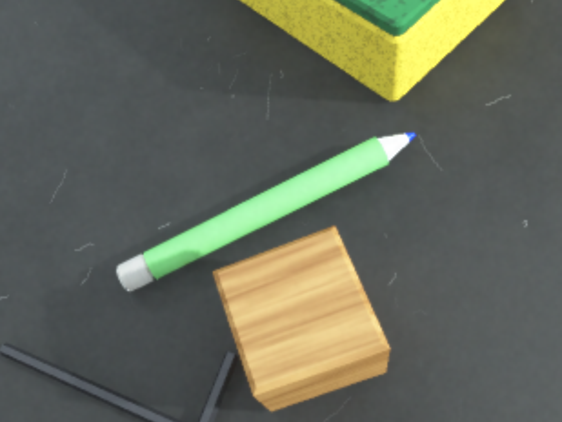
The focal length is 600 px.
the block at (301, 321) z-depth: 14.8 cm
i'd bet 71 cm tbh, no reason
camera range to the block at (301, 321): 14.8 cm
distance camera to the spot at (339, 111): 21.2 cm
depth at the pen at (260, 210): 19 cm
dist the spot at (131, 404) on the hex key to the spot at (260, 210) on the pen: 7.1 cm
